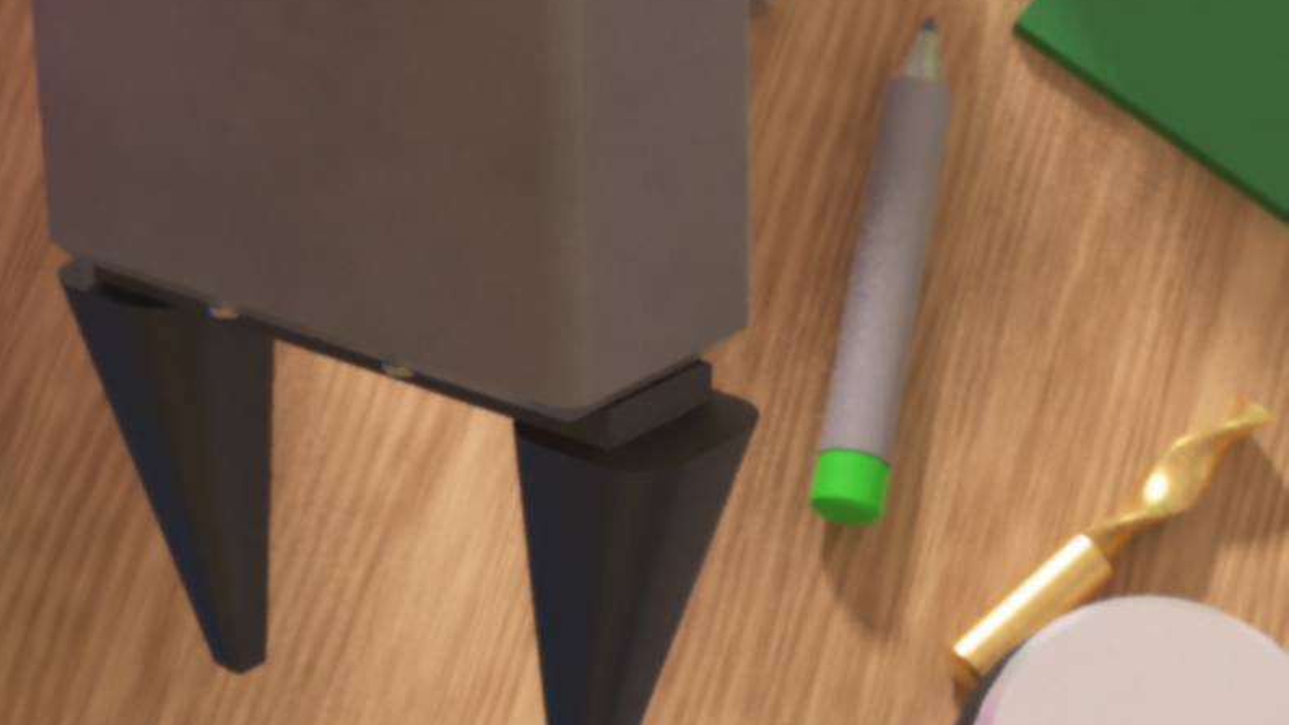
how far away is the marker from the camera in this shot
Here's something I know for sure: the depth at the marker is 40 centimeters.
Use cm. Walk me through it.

Depth: about 40.0 cm (given)
Answer: 40.0 cm
